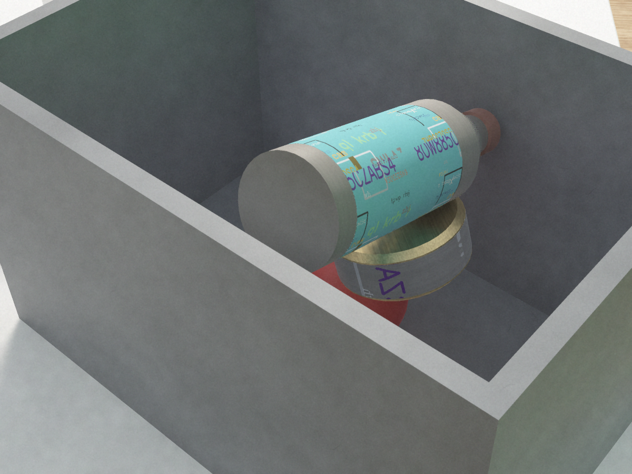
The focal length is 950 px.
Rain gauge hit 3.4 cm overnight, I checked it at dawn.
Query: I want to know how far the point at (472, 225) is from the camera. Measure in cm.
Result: 68.2
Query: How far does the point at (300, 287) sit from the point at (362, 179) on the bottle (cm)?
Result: 8
